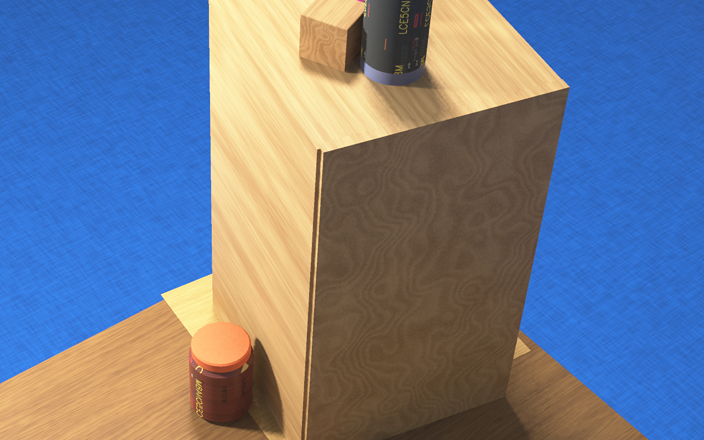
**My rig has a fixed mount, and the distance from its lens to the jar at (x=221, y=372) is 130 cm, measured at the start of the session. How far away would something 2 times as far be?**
260 cm

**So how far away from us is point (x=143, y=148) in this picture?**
269 cm

